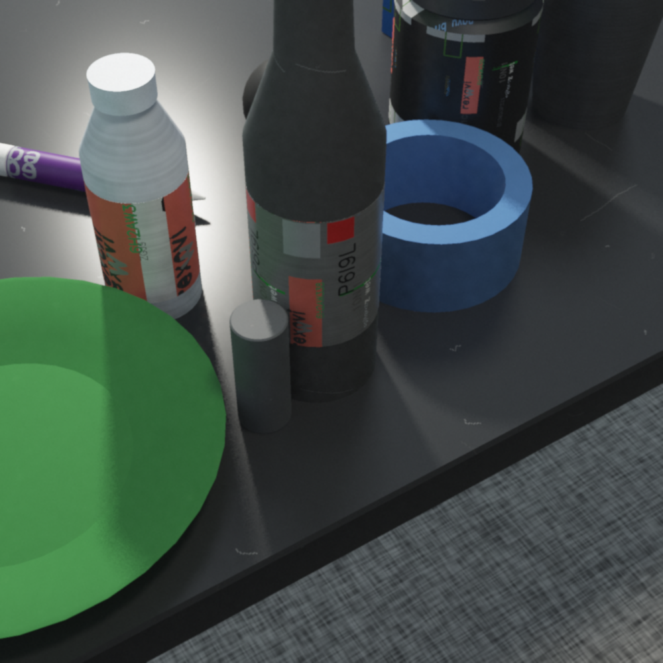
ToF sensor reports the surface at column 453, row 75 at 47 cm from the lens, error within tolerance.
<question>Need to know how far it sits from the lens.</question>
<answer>47 cm</answer>
